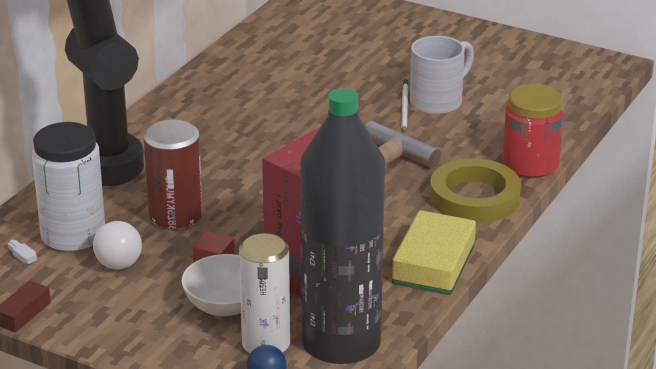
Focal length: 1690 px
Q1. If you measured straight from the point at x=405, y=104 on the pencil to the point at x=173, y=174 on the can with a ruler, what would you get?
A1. roughly 1.4 ft

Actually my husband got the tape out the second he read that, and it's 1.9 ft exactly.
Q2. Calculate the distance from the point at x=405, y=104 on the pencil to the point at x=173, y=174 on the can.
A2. 1.9 ft

